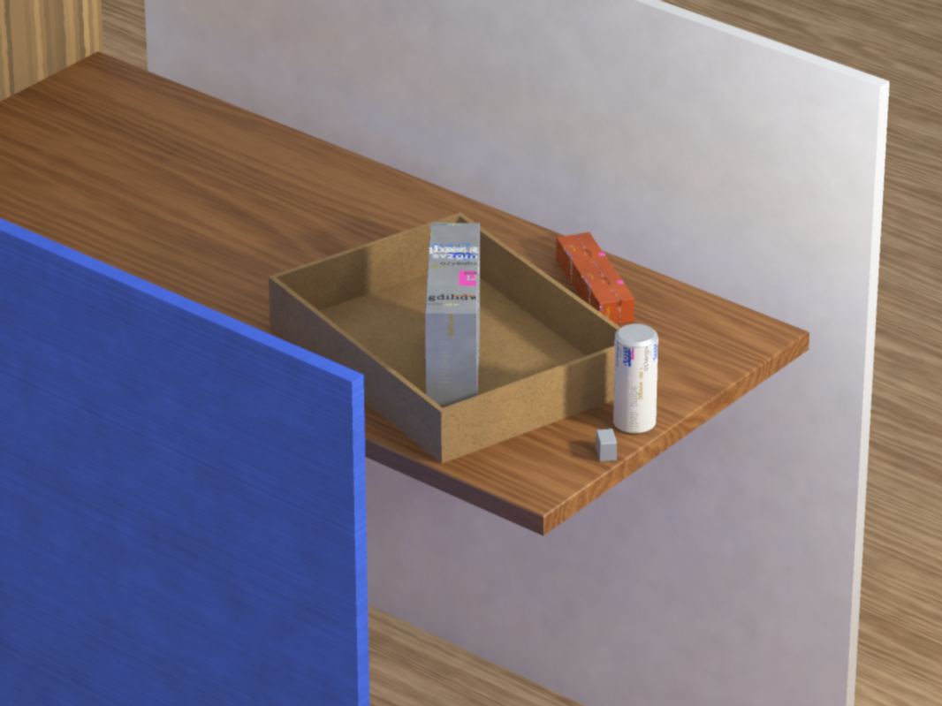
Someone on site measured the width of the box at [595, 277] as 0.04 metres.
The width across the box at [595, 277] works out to 0.04 metres.
